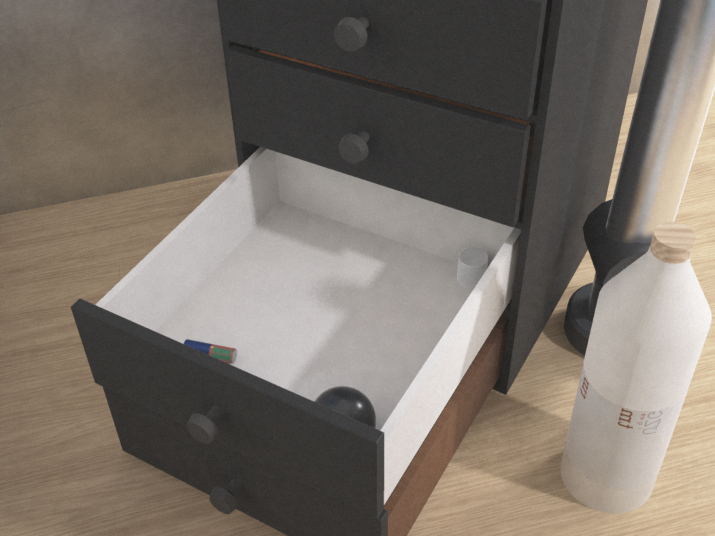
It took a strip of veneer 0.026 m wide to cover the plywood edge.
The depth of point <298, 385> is 0.851 m.
